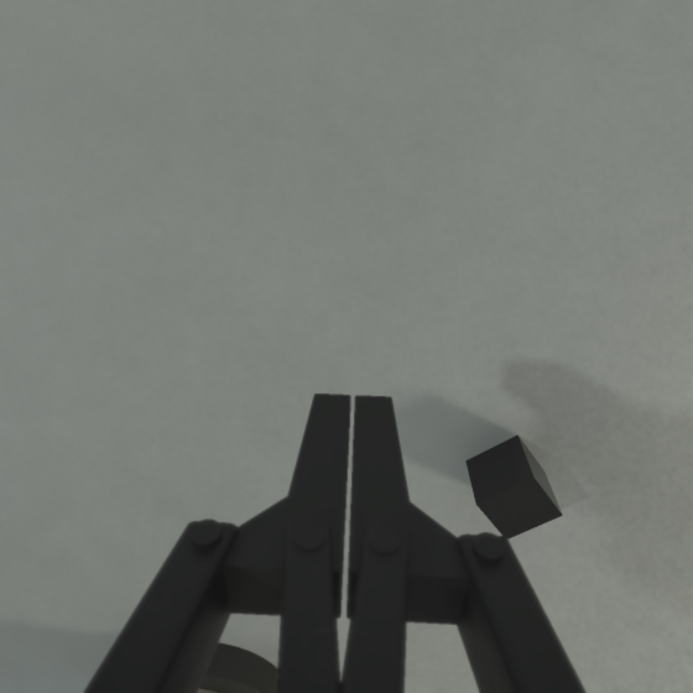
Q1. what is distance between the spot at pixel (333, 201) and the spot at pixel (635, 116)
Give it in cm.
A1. 8.9

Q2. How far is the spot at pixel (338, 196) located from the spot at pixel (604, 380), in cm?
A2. 11.7

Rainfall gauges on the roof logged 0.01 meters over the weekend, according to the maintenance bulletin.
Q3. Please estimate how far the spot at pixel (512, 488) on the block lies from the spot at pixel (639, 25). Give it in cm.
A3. 14.6

